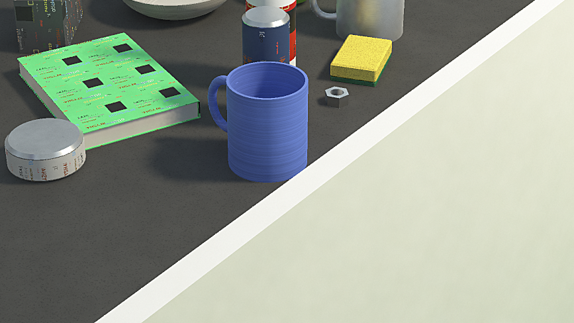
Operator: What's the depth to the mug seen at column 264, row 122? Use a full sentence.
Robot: The distance between the lens and the mug seen at column 264, row 122 is 45.4 in.
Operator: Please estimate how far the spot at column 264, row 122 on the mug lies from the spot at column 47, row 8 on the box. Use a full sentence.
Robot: Measured point to point, the spot at column 264, row 122 on the mug and the spot at column 47, row 8 on the box are 16.3 in apart.
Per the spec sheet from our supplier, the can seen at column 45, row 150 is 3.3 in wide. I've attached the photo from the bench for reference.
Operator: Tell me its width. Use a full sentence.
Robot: For the can seen at column 45, row 150, the width is 3.3 in.
